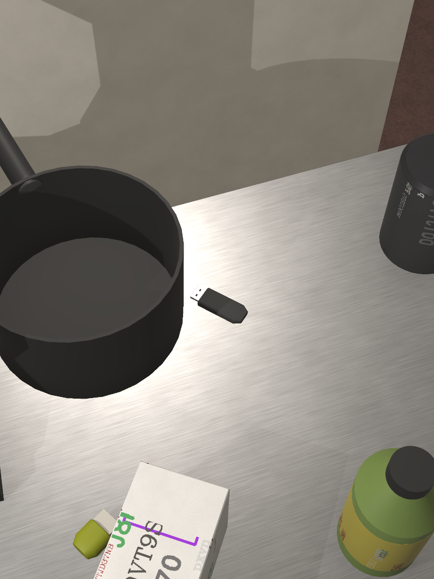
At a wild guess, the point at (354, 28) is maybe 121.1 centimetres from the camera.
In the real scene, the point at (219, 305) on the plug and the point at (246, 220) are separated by 10.3 centimetres, point to point.
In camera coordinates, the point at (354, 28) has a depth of 117.2 centimetres.
